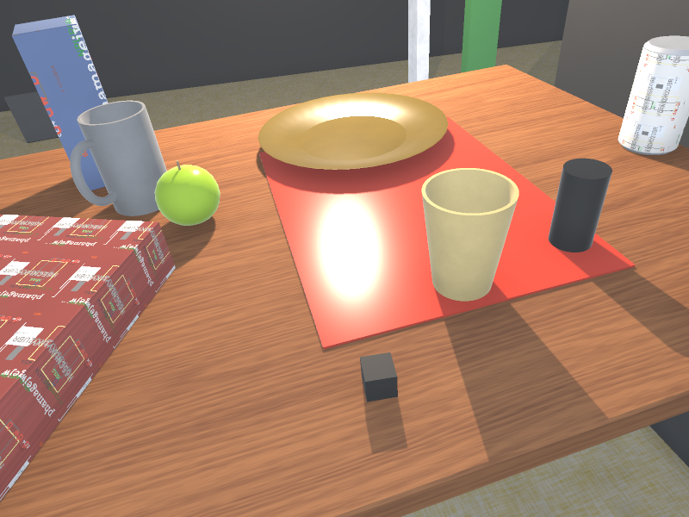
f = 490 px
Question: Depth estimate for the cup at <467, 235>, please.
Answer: 36.4 cm.

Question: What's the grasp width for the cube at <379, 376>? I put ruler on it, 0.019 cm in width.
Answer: That 0.019 cm doesn't fit this picture. I'd estimate 2.3 cm.

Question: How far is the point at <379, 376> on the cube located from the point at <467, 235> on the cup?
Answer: 12.3 cm.

